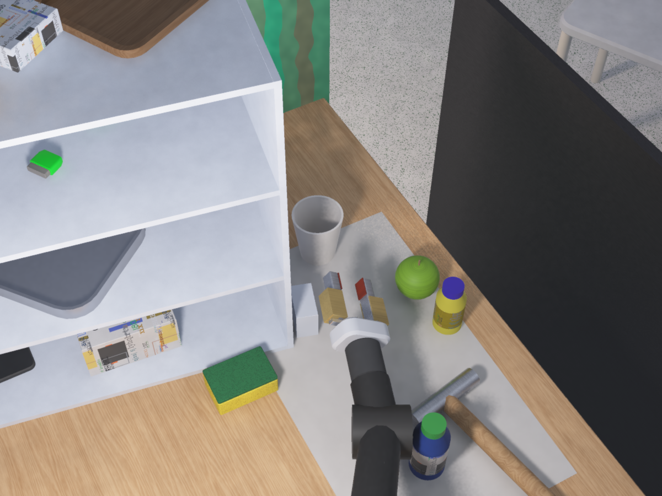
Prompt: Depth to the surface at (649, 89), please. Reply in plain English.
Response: About 278 cm.

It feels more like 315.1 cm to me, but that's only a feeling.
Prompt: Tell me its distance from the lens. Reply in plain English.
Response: About 278 cm.

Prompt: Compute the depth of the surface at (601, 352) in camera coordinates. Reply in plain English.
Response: That's 172.7 cm.

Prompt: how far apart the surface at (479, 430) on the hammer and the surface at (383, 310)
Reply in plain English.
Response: roughly 20.2 cm

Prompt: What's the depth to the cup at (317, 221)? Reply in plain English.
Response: I'd estimate 146.1 cm.

